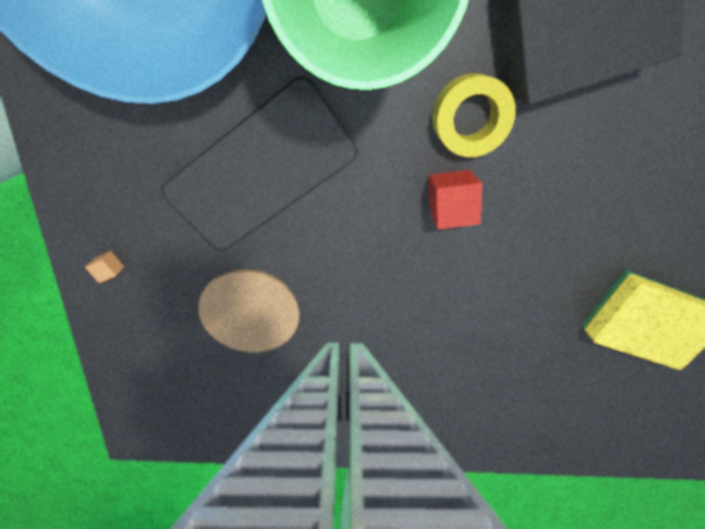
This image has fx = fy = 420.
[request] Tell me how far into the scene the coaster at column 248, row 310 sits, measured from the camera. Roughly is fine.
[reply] around 38 cm
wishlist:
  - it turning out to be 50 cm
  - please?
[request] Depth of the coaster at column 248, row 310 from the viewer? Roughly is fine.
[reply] around 38 cm
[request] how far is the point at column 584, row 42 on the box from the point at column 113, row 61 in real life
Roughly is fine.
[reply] around 29 cm
